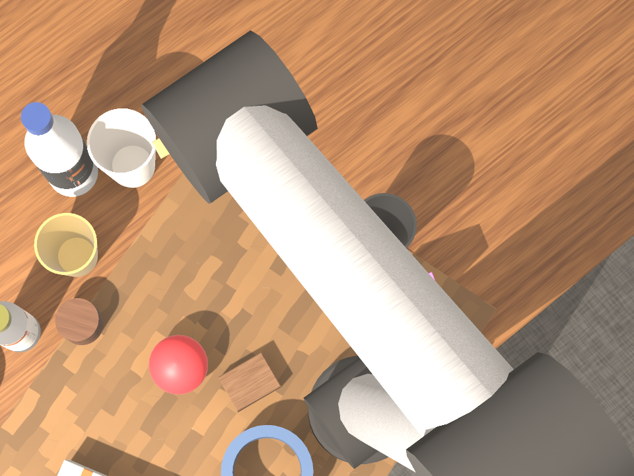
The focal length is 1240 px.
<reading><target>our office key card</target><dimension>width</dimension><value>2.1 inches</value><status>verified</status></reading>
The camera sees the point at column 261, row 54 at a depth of 35.8 inches.
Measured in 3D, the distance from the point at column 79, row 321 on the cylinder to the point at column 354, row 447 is 13.7 inches.
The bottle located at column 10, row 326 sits 51.9 inches from the camera.
